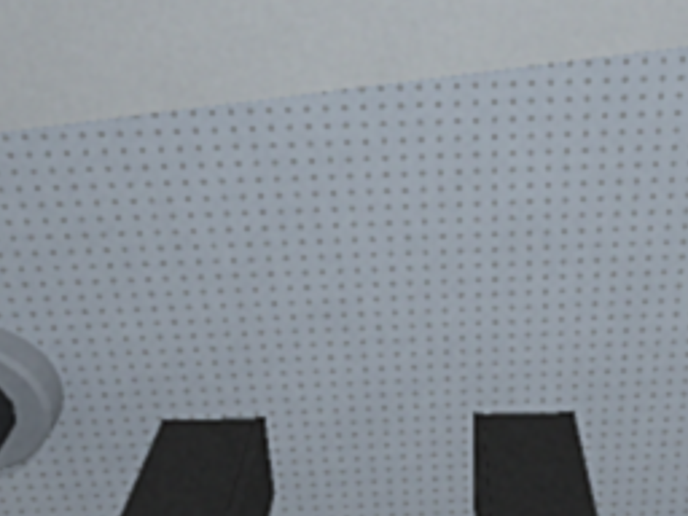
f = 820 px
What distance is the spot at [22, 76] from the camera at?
424 mm

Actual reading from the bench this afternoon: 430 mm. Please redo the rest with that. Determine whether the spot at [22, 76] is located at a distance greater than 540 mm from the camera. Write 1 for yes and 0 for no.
0

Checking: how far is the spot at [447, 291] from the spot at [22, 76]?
251 mm

